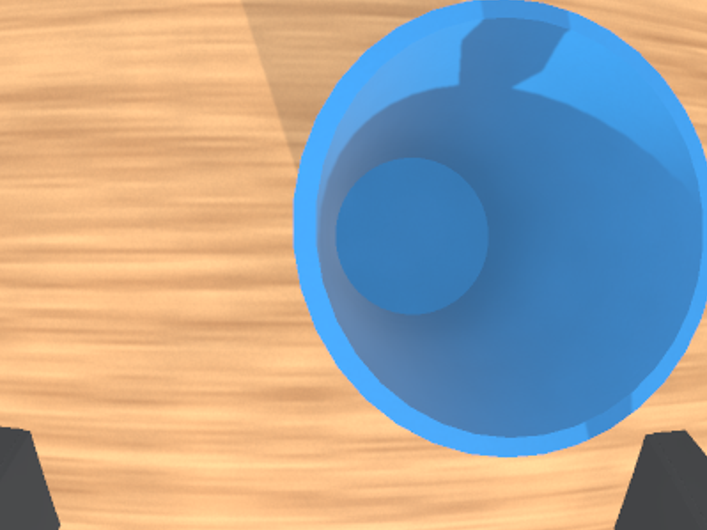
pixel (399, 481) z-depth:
17.1 centimeters.
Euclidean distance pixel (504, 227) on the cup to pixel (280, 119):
6.3 centimeters.
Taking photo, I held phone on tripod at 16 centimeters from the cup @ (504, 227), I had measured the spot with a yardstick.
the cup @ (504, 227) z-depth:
16 centimeters.
